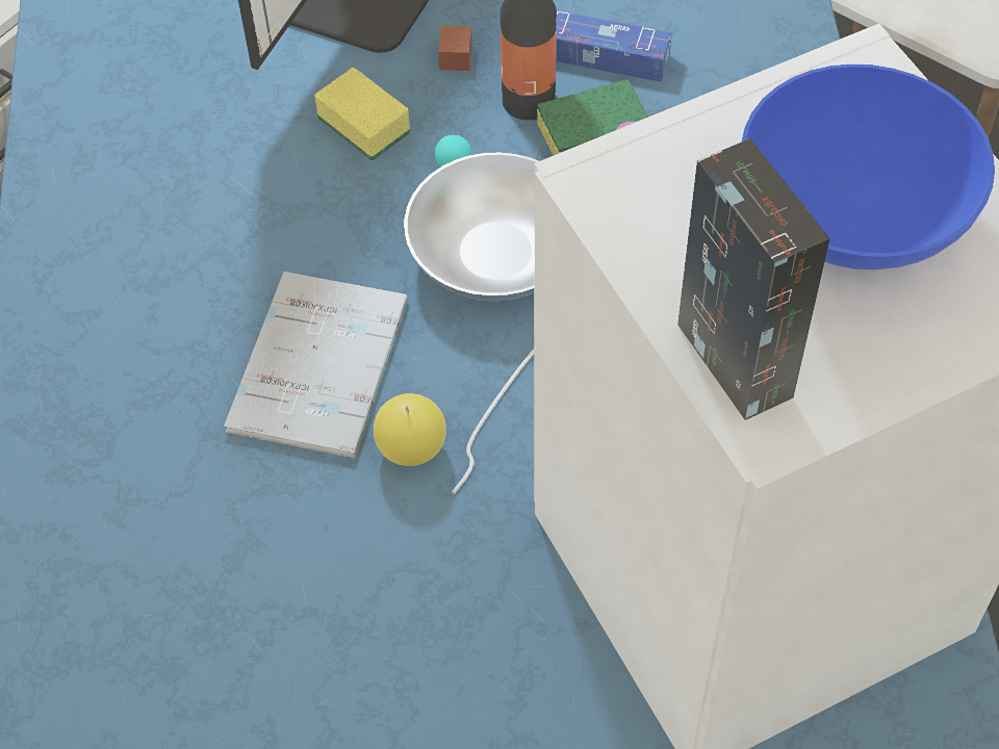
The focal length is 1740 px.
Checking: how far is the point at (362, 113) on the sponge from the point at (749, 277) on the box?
0.949 metres
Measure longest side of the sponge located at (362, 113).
0.099 metres
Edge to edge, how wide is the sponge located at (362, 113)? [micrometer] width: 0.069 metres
0.069 metres
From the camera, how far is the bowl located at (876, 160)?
1.25 metres
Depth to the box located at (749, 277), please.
1.036 metres
